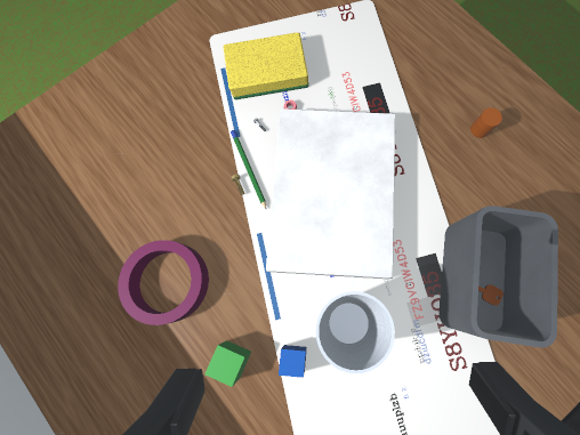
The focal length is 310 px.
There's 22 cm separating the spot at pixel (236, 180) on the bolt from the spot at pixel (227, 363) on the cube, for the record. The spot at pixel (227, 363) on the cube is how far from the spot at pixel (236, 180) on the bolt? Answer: 22 cm
